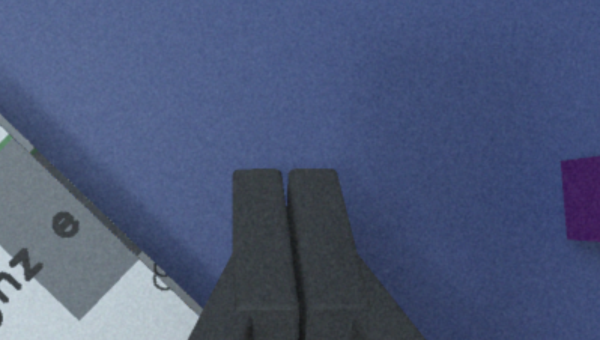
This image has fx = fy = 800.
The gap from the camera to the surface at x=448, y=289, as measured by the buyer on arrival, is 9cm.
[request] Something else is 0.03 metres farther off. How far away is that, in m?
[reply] 0.12 metres
